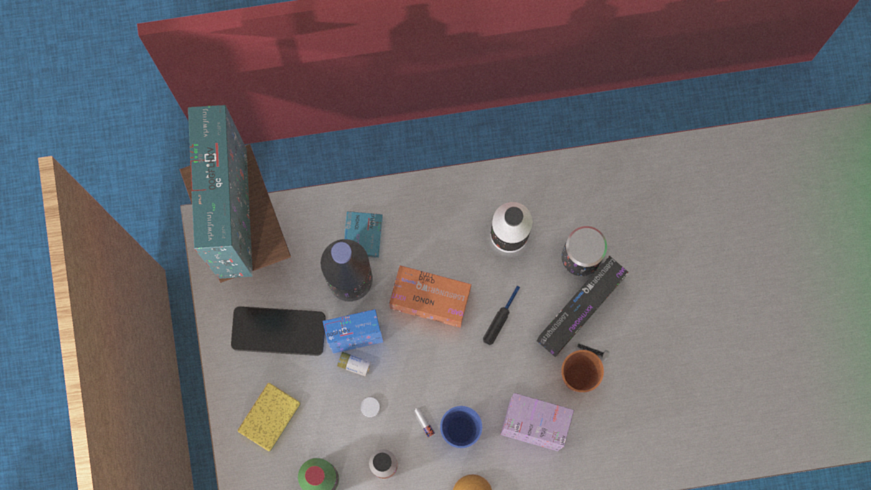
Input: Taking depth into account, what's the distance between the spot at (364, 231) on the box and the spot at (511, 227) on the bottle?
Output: 0.27 meters
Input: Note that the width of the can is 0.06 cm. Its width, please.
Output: It looks closer to 0.06 meters, so I'd double-check that 0.06 cm.
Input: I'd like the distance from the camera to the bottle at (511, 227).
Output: 3.05 meters
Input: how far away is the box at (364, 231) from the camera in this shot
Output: 3.18 meters
